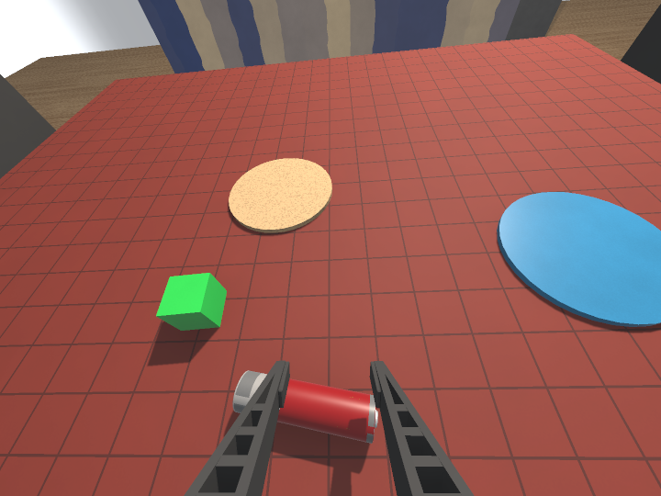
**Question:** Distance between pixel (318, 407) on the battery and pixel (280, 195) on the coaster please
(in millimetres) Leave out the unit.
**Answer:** 159

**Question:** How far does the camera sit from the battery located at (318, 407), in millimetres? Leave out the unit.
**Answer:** 112

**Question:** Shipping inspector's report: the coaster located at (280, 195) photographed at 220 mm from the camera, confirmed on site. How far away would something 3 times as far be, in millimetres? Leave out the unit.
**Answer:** 660

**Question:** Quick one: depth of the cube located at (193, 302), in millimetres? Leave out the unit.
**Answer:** 143

